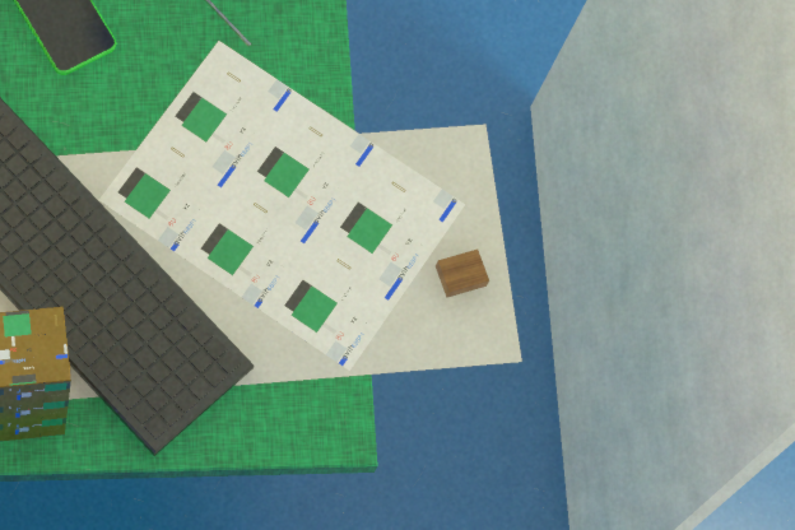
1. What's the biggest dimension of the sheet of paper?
30 cm
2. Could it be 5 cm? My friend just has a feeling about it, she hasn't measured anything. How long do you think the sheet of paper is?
30 cm
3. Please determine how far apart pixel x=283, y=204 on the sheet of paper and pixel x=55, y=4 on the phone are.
31 cm
